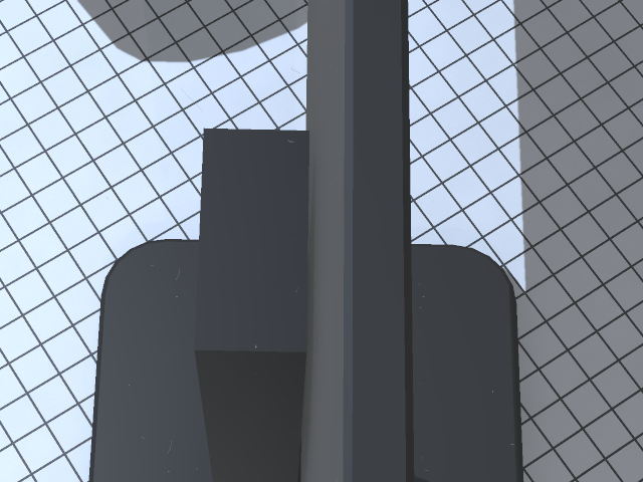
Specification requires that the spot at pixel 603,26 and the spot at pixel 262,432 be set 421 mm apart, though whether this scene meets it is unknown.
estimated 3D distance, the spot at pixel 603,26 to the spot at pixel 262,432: 357 mm
